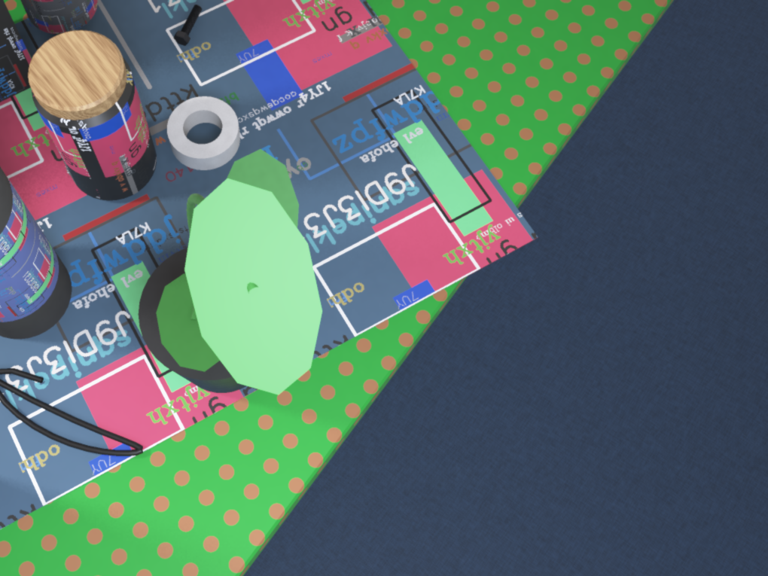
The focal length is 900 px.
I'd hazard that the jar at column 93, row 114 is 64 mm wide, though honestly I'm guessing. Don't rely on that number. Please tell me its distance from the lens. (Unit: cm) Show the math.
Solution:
Real size ≈ 6.8 cm
Edge pixels: (51, 136), (137, 93)
Size in pixels = sqrt((137 - 51)^2 + (136 - 93)^2) = 96 px
Depth = focal length * real size / size in pixels = 900 * 6.8 / 96 = 63.8 cm
